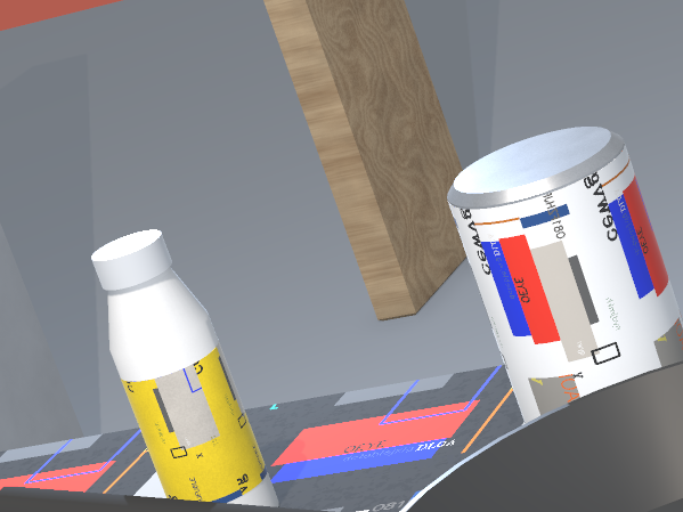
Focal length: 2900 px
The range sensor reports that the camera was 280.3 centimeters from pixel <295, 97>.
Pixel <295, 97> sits 280.3 centimeters from the camera.
